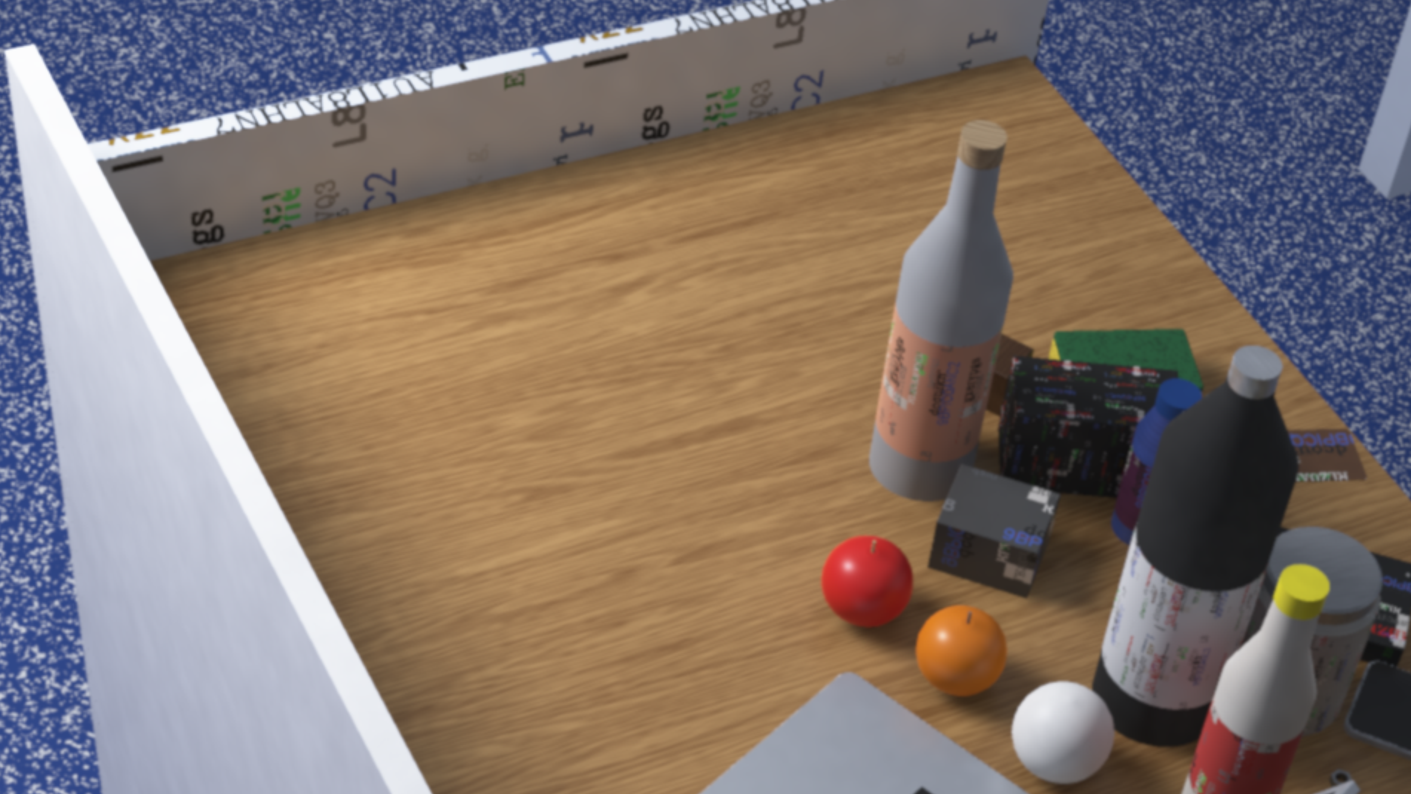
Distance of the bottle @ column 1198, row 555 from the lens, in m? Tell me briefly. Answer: The distance between the lens and the bottle @ column 1198, row 555 is 1.75 m.
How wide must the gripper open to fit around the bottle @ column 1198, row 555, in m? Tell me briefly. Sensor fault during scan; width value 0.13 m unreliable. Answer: For the bottle @ column 1198, row 555, the width is 0.09 m.
